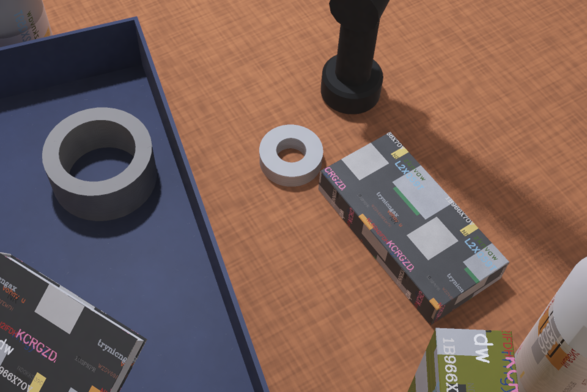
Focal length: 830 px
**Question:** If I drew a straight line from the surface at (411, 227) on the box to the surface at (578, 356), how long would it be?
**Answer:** About 22.8 cm.

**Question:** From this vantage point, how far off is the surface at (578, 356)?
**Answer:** About 62.5 cm.

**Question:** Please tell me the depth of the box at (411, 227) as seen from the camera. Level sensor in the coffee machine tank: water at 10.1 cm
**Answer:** About 80.9 cm.

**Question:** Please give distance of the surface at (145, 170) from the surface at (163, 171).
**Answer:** About 5.4 cm.

